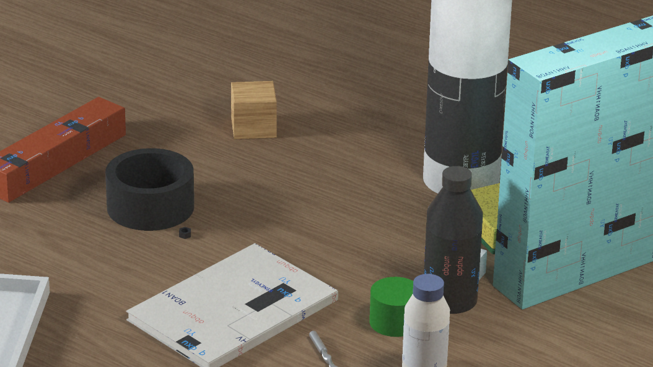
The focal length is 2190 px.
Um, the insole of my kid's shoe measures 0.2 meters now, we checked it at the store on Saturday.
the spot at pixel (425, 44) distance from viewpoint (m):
2.8
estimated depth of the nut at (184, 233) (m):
2.4
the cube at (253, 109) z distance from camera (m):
2.57
